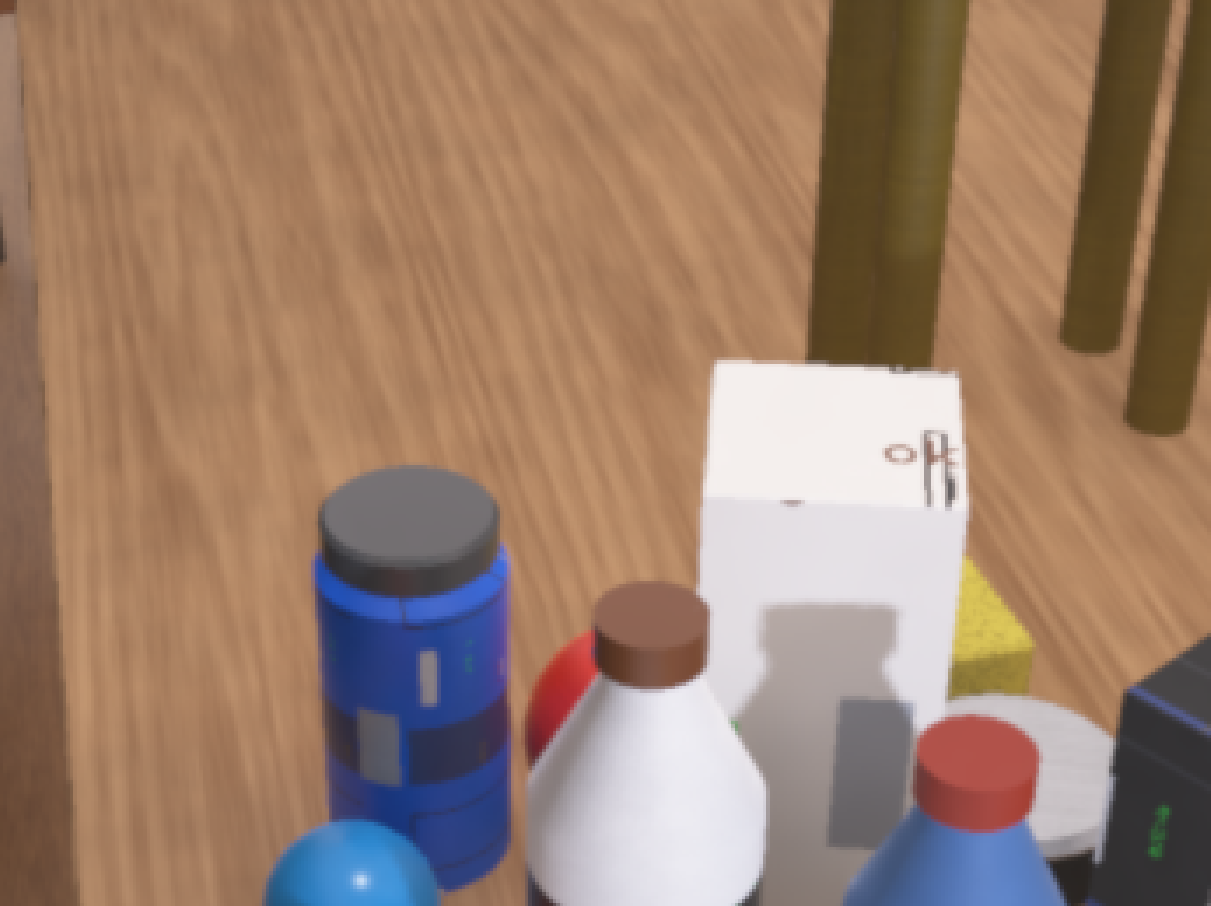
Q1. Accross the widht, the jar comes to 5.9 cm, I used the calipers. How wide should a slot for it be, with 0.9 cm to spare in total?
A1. 6.8 cm.

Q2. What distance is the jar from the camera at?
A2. Around 77.1 cm.

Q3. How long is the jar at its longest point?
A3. Around 12.9 cm.

